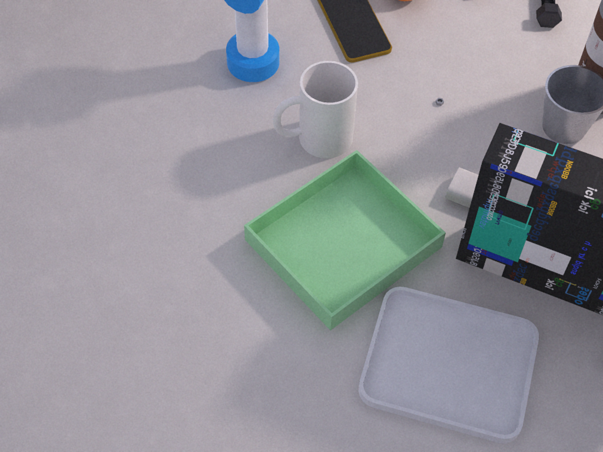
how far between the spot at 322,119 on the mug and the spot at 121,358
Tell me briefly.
375 millimeters
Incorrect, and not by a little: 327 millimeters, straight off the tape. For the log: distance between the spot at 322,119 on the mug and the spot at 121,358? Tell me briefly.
327 millimeters, going by the figure you gave.
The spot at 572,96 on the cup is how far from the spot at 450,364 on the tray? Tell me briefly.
368 millimeters
